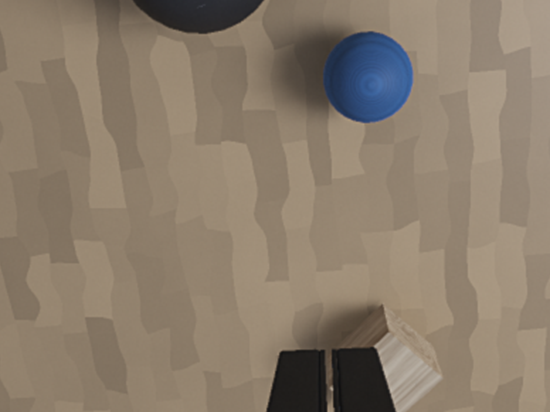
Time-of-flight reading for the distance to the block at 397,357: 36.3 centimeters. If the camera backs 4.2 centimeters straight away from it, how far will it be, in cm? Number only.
40.5
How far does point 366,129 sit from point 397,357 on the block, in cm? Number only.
11.4
